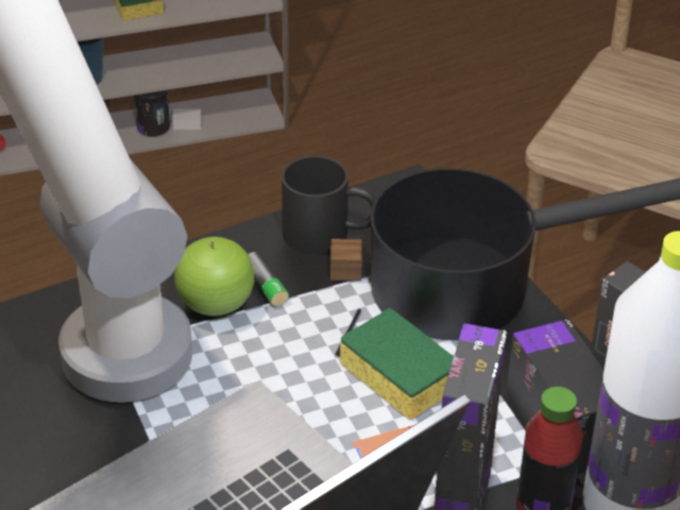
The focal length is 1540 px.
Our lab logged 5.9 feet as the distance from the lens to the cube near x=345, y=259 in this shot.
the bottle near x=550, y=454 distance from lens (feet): 4.8
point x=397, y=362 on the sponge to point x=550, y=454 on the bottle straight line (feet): 0.8
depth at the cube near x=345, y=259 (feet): 5.9
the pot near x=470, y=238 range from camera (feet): 6.1
